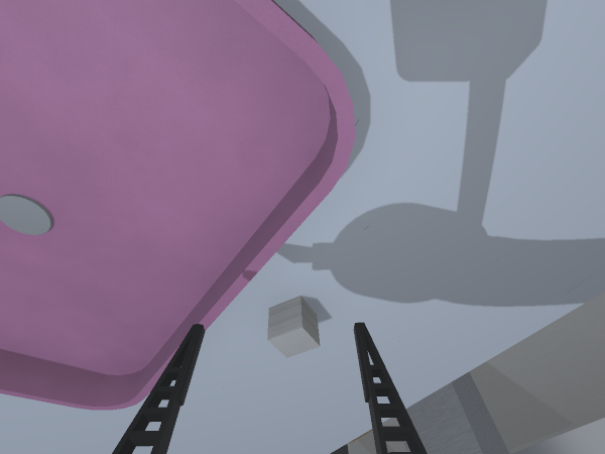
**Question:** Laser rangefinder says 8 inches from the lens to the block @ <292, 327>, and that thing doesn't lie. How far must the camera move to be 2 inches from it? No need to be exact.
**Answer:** It works out to 6 inches.

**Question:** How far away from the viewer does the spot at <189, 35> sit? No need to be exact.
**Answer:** The depth is 5 inches.

